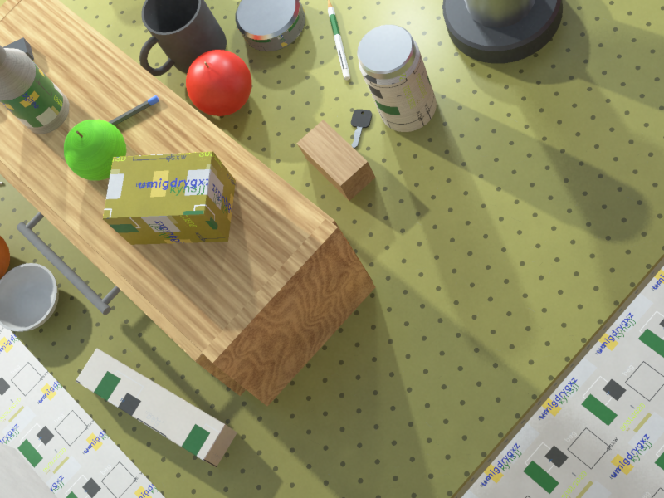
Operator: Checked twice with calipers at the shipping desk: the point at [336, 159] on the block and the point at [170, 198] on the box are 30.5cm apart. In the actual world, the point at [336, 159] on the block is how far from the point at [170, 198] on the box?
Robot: 30.5cm
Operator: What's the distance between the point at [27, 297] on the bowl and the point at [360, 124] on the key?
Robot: 54.2cm
